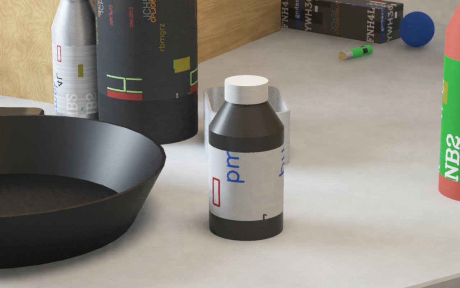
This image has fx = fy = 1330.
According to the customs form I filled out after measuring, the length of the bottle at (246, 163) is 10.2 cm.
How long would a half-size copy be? 5.1 cm
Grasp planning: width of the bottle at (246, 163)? 4.7 cm
